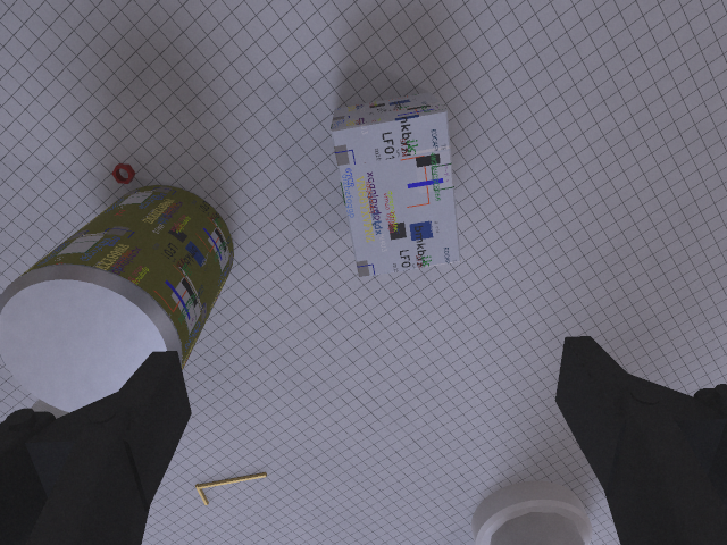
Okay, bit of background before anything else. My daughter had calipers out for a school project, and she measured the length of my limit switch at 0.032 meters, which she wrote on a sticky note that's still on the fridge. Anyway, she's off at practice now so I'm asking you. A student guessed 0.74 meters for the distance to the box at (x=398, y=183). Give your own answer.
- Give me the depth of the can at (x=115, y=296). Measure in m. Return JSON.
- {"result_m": 0.194}
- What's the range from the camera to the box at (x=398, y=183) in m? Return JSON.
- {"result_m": 0.231}
